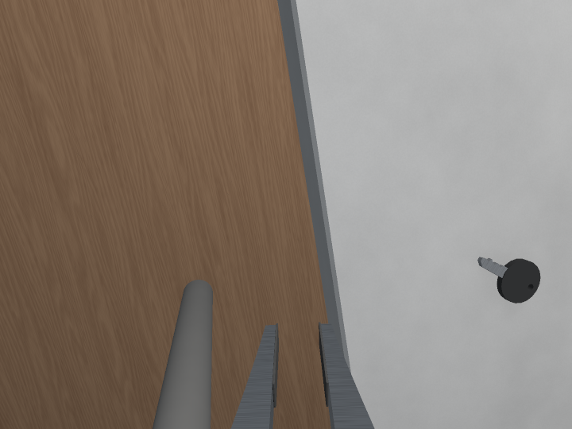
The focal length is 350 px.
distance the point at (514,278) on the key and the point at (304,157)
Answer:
about 14.3 cm
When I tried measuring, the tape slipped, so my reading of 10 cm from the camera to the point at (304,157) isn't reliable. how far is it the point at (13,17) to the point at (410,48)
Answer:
about 111.2 cm
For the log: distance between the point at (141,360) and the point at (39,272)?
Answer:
about 39.4 cm
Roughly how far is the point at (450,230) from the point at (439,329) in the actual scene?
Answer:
about 6 cm
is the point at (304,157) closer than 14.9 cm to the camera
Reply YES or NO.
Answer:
NO
